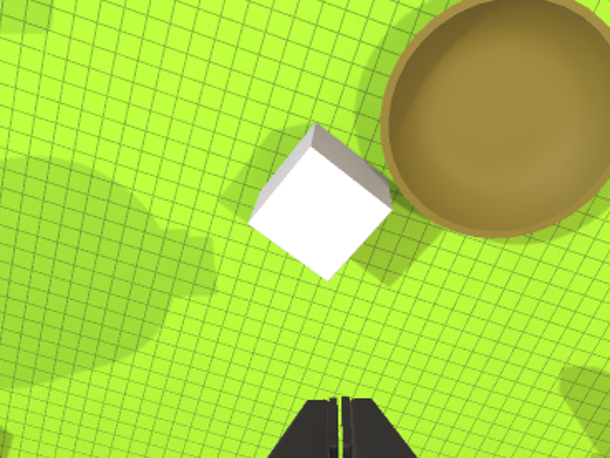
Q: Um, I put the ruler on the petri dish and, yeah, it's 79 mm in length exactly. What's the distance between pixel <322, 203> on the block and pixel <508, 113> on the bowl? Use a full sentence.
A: In the real scene, pixel <322, 203> on the block and pixel <508, 113> on the bowl are separated by 78 mm, point to point.
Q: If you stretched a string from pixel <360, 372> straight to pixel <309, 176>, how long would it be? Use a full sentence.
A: In the real scene, pixel <360, 372> and pixel <309, 176> are separated by 111 mm, point to point.
